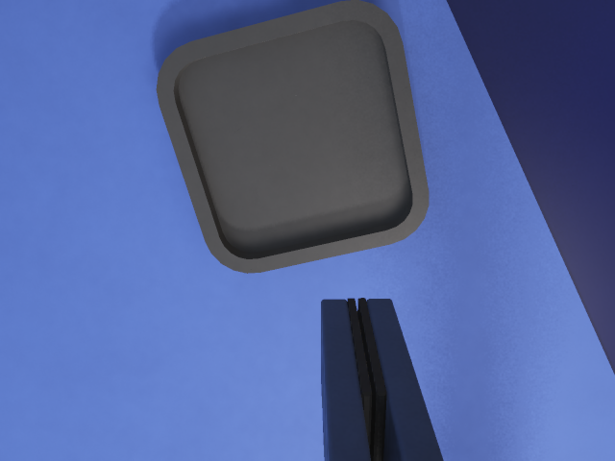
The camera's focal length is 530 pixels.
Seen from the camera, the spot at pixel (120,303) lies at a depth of 253 mm.
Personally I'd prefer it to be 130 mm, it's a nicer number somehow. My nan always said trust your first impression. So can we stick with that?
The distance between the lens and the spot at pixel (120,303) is 253 mm.
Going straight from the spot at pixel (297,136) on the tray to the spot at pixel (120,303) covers 118 mm.
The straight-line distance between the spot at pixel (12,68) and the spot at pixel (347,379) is 204 mm.
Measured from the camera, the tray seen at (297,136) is 221 mm away.
